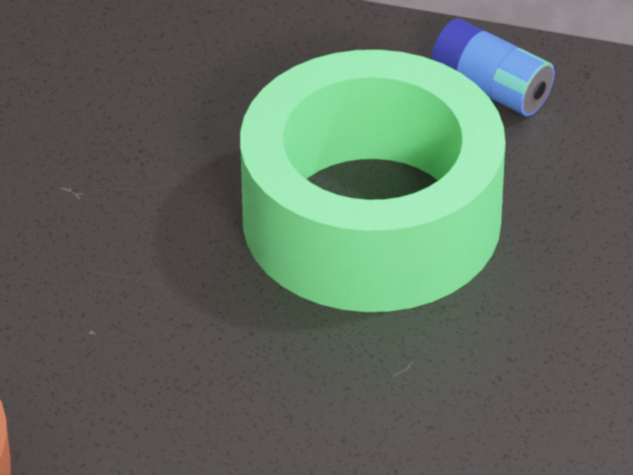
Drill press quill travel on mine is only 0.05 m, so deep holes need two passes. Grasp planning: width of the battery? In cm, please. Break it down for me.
Distance ≈ 140.7 cm
Endpoints: (481, 89), (505, 41)
Size in the image = √((505 − 481)² + (89 − 41)²) = 54 px
Focal length ≈ 3150 px
True size = distance × size in the image ÷ focal length = 140.7 × 54 ÷ 3150 = 2.4 cm
